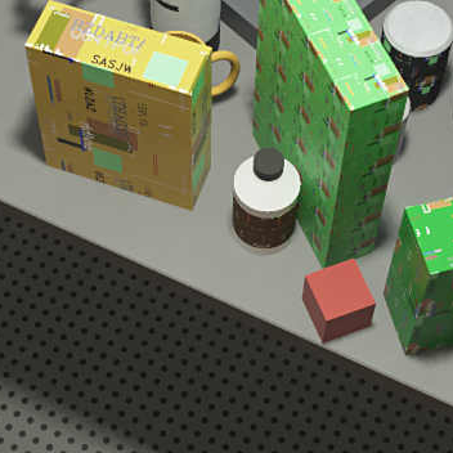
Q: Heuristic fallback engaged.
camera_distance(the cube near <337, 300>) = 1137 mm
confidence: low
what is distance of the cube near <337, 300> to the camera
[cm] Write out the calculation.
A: Physical size ≈ 6.5 cm
Edges: (308, 311), (368, 289)
Size in the image = √((368 - 308)² + (311 - 289)²) = 64 px
Focal length ≈ 1350 px
Depth = focal length · physical size / size in the image = 1350 · 6.5 / 64 = 137.1 cm
